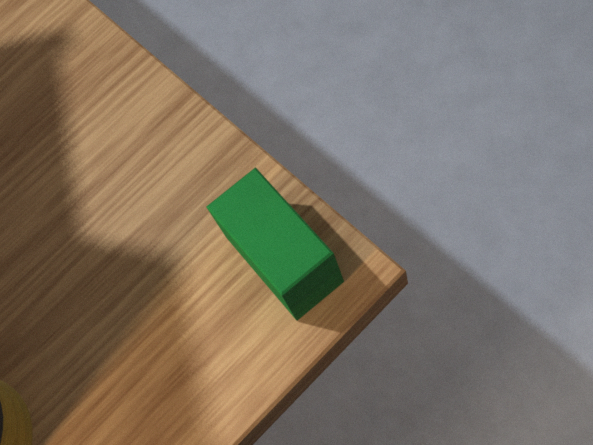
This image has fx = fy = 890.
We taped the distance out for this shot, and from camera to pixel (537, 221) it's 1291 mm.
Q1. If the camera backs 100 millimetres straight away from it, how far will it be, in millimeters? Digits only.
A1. 1391

